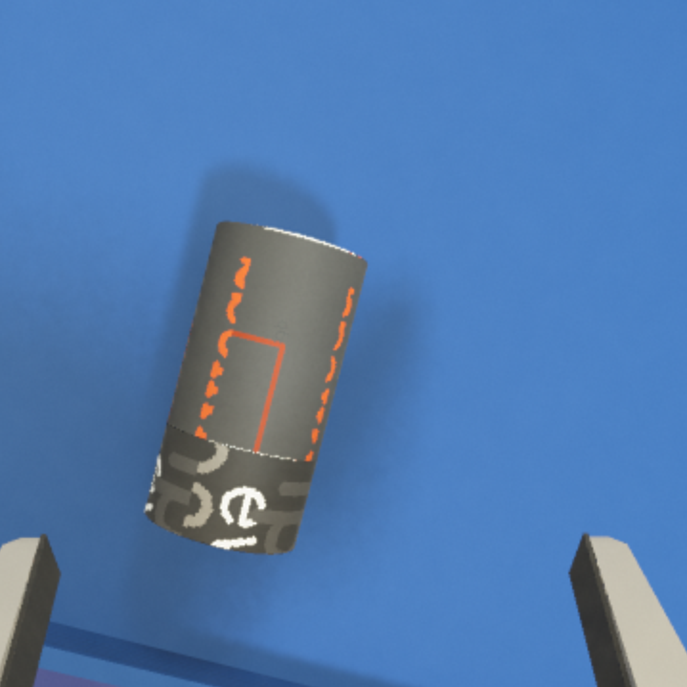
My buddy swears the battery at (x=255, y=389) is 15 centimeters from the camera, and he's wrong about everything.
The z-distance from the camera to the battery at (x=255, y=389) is 13 centimeters.
